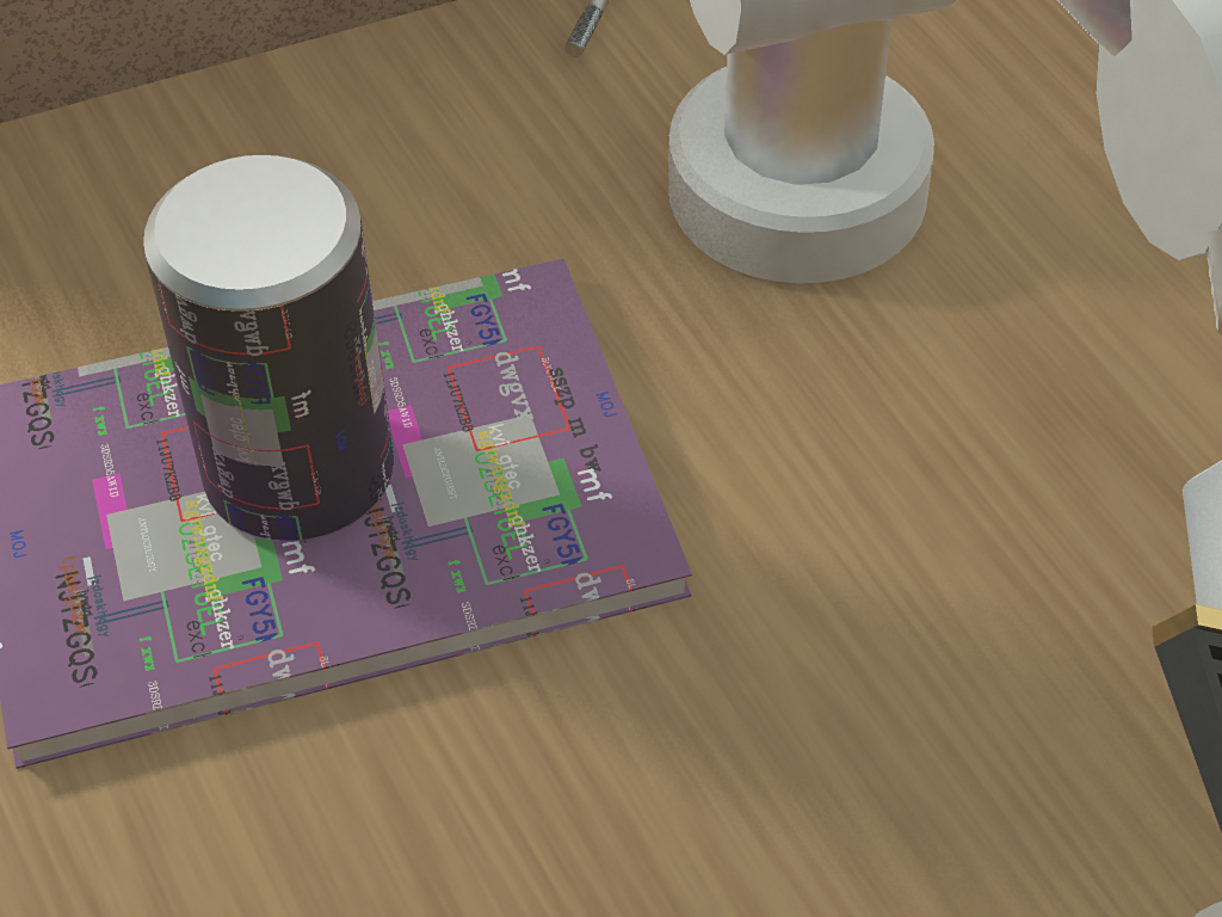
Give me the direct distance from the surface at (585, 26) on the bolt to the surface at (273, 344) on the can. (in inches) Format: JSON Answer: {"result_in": 12.1}
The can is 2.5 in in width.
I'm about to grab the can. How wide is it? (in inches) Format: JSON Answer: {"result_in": 2.5}
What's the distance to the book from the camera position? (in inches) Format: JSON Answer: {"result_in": 28}
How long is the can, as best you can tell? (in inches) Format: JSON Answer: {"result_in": 5.1}
